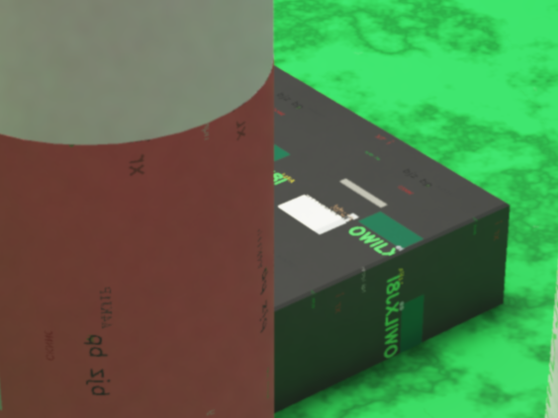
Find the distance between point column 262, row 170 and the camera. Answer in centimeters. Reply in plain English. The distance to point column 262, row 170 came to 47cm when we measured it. Point column 262, row 170 is at a depth of 47 cm.
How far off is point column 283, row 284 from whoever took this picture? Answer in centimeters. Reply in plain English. Seen from the camera, point column 283, row 284 lies at a depth of 59.8 cm.
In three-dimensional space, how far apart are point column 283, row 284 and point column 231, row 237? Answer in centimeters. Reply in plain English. Straight-line distance, point column 283, row 284 to point column 231, row 237: 13.4 cm.
